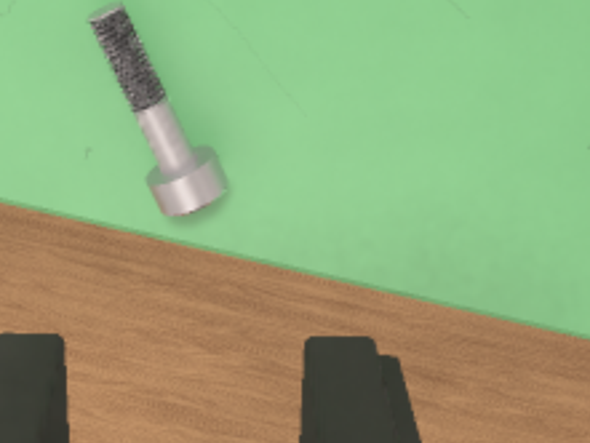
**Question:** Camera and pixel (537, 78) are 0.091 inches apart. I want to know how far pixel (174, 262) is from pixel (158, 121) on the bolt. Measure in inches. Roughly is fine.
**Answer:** 39 inches

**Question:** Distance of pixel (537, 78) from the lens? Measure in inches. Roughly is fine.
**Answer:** I think there's been a mix-up: it looks like 10 inches, not 0.091 inches.

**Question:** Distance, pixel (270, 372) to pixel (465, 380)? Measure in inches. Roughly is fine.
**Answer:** 8 inches

